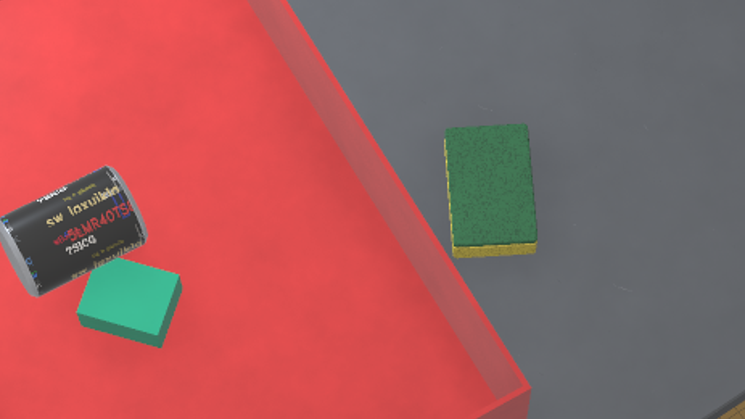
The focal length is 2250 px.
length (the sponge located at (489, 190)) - 0.12 metres
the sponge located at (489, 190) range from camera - 1.96 metres
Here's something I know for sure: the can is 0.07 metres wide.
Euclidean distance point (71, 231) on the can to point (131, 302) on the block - 0.09 metres
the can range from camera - 1.81 metres
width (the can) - 0.07 metres
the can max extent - 0.11 metres
